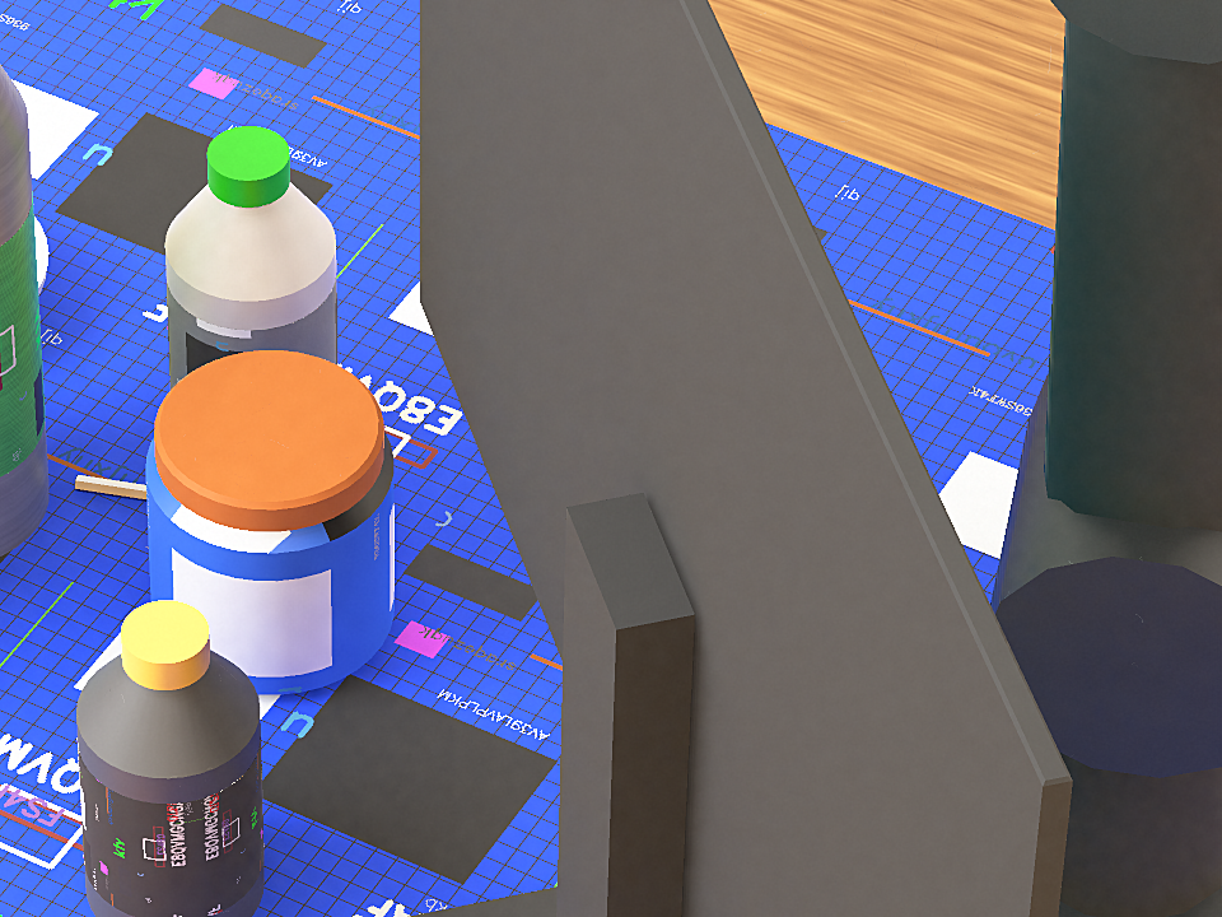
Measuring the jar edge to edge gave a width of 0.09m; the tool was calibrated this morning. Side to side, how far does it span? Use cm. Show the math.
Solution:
Physical size = 9.0 cm (your figure)
So the width is 9.0 cm.
